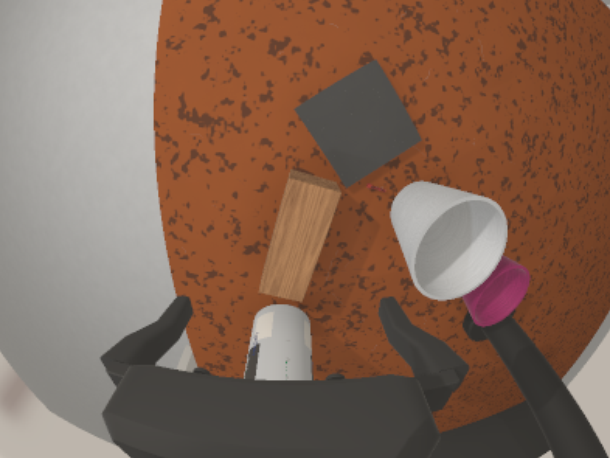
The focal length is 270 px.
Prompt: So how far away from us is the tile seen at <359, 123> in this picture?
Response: 21.2 cm

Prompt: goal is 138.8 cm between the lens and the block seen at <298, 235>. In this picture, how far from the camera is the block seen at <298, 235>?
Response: 22.2 cm

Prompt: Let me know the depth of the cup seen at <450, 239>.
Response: 23.4 cm

